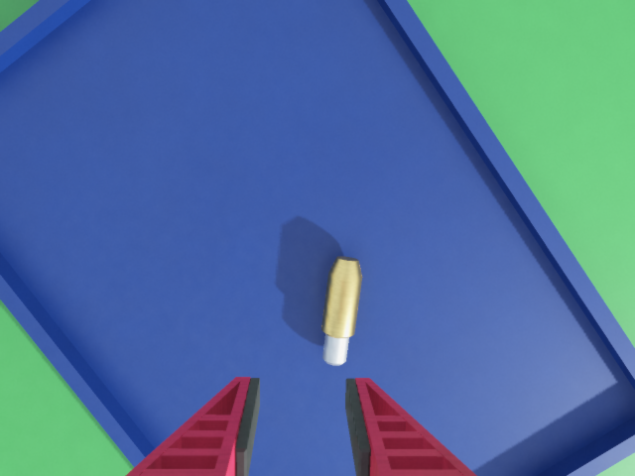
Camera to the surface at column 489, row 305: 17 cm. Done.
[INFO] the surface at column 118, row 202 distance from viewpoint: 16.9 cm
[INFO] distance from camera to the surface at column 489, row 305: 17 cm
